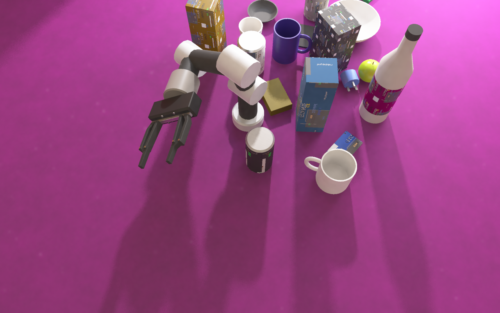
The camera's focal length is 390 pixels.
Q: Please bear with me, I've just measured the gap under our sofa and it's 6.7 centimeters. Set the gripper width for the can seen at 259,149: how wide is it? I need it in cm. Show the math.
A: Depth ≈ 87.5 cm
Endpoints: (245, 150), (273, 150)
Span in pixels = 273 - 245 = 28 px
Real span = depth · span in pixels / focal length = 87.5 · 28 / 390 = 6.3 cm
